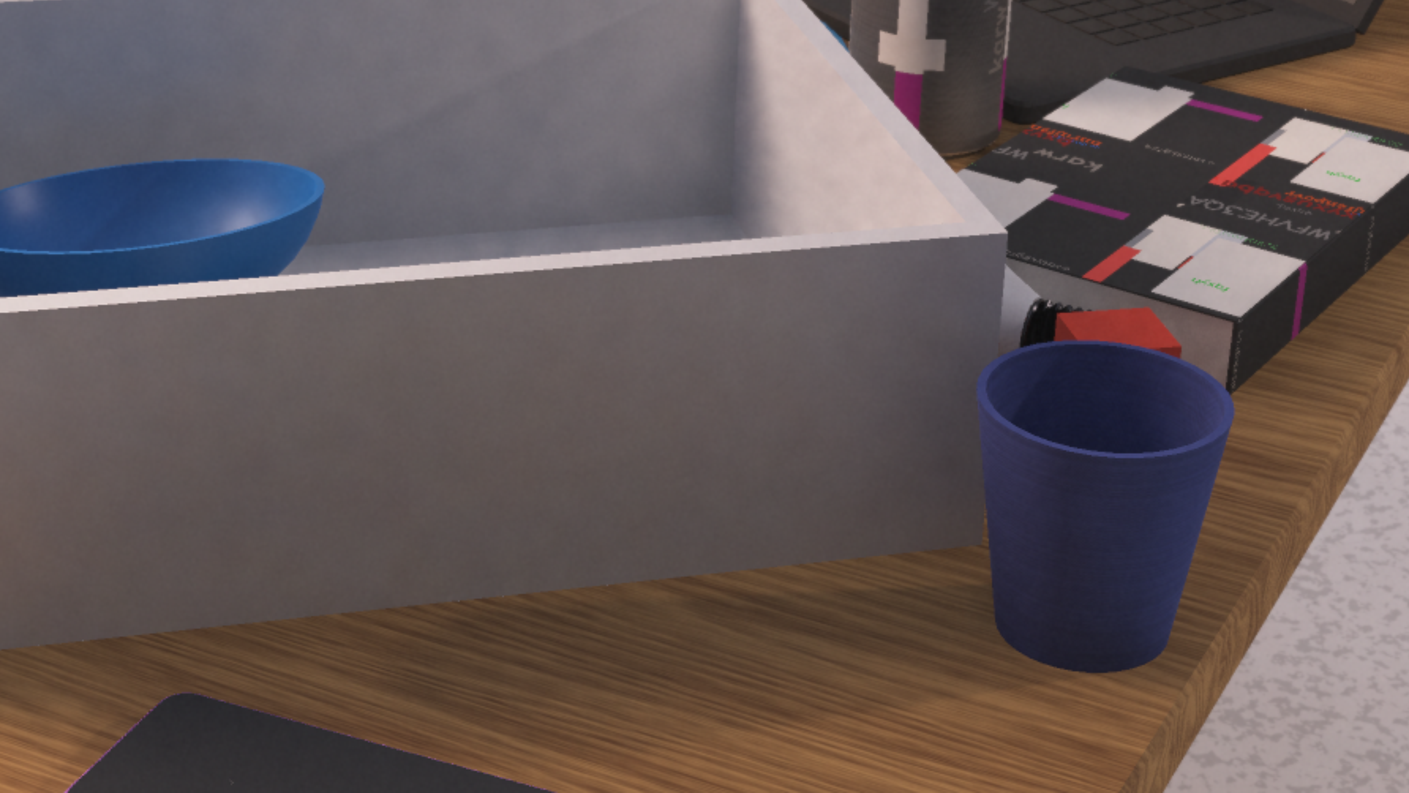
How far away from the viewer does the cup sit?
88.3 cm.

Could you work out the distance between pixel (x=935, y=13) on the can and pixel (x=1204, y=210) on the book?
16.6 cm.

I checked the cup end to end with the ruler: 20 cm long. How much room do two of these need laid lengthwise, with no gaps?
40 cm.

